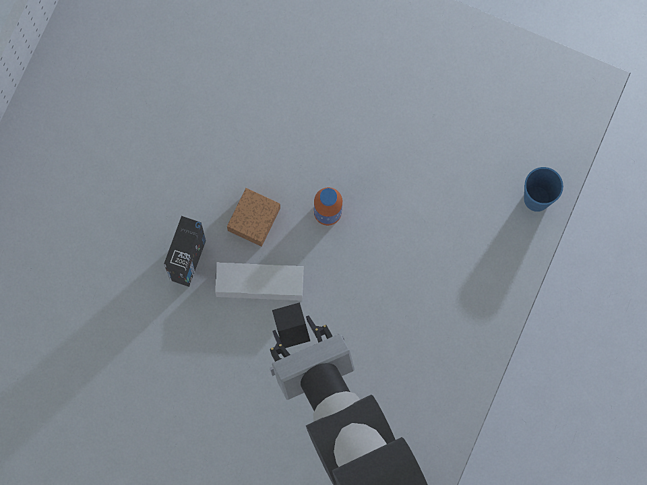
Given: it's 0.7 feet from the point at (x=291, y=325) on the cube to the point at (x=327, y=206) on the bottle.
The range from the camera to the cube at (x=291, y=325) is 8.8 feet.
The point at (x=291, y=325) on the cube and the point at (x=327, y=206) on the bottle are 0.7 feet apart.
